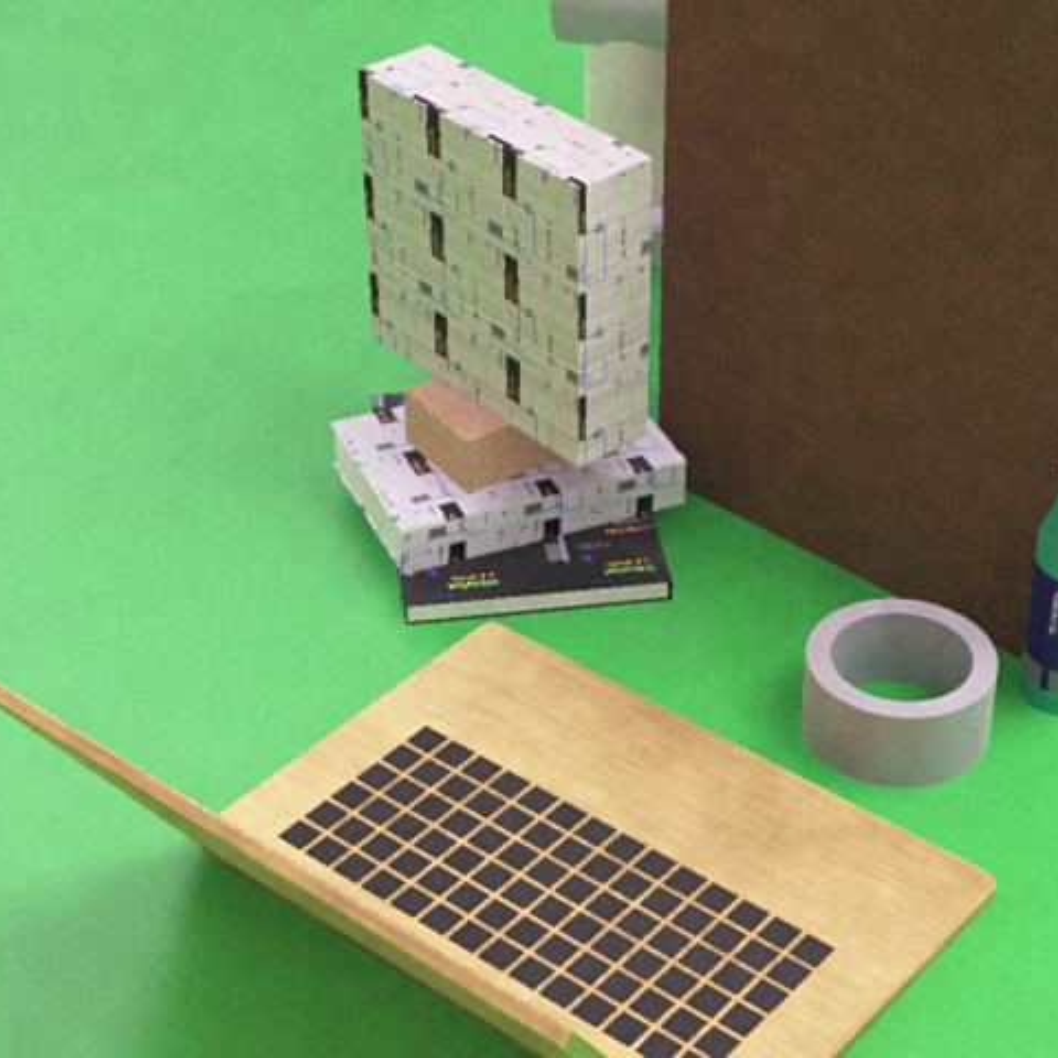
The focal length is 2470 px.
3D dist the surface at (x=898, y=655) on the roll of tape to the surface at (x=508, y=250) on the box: 0.3 metres.
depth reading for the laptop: 1.2 metres.
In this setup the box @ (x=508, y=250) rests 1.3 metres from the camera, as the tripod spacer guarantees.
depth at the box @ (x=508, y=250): 1.3 metres.
